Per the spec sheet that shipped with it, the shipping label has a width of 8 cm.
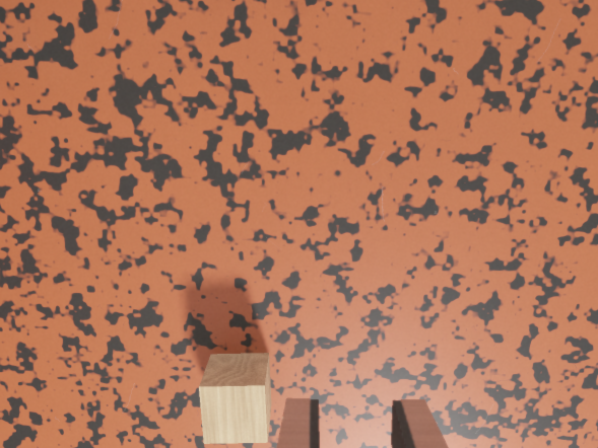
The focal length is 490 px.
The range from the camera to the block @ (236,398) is 18 cm.
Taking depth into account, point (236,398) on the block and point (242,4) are 15 cm apart.
